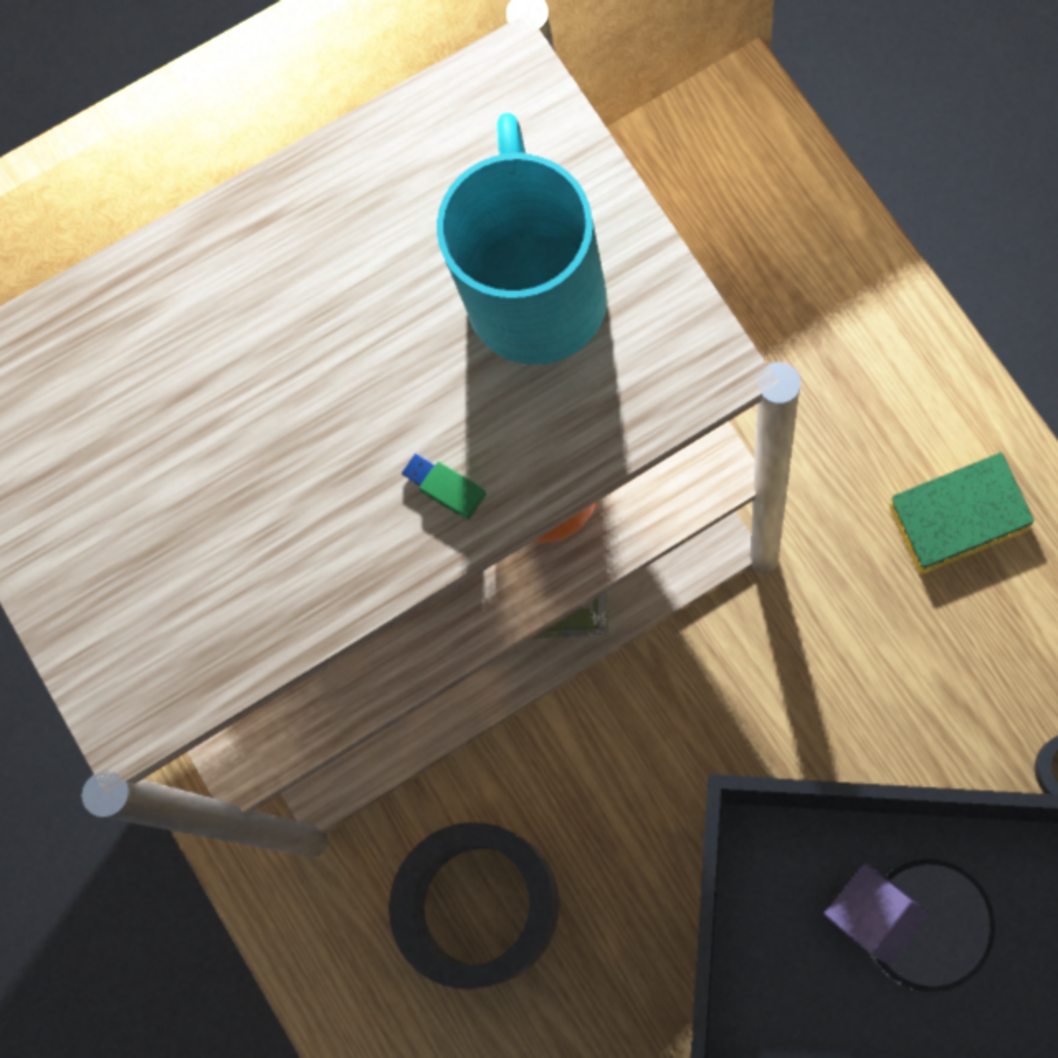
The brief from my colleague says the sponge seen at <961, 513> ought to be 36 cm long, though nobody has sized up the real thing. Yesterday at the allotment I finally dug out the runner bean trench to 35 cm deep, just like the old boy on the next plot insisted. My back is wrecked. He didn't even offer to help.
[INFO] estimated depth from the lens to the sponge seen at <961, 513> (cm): 116
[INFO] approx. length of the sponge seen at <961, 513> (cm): 9
